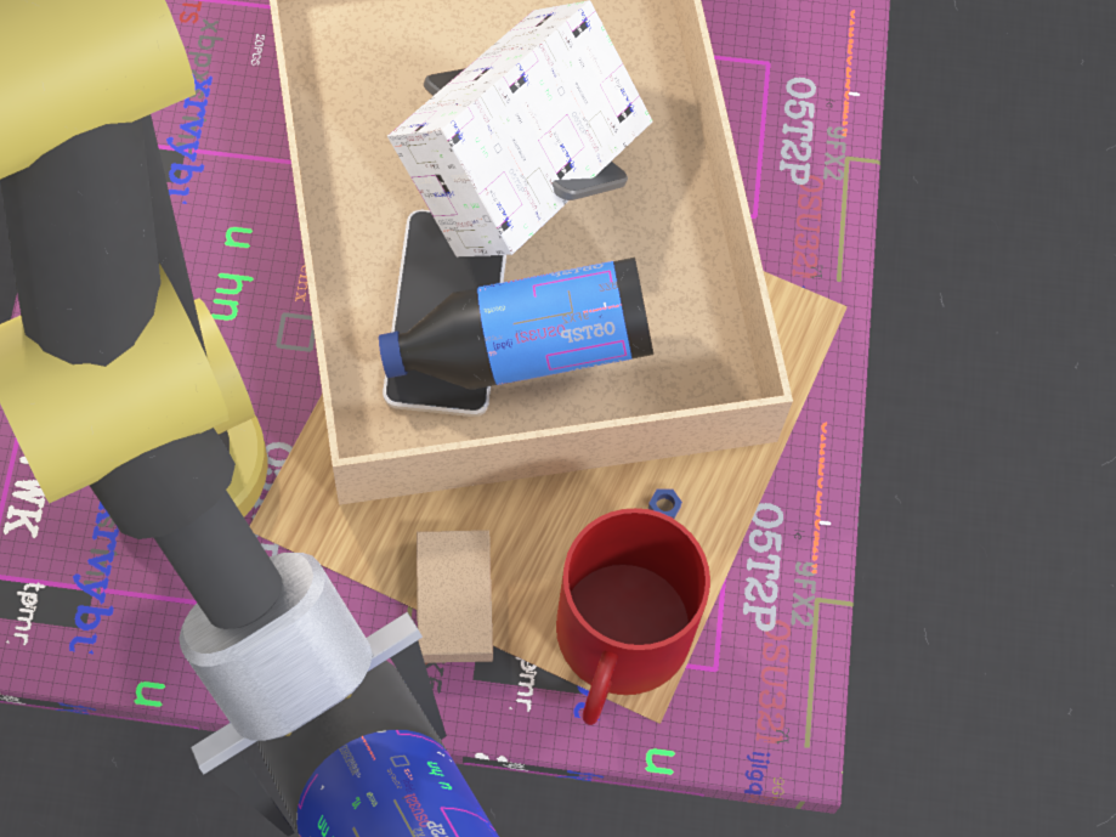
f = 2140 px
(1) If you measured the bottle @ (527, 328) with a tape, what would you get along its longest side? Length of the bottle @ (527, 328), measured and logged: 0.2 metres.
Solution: 0.2 metres.
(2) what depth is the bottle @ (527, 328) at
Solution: About 1.6 metres.
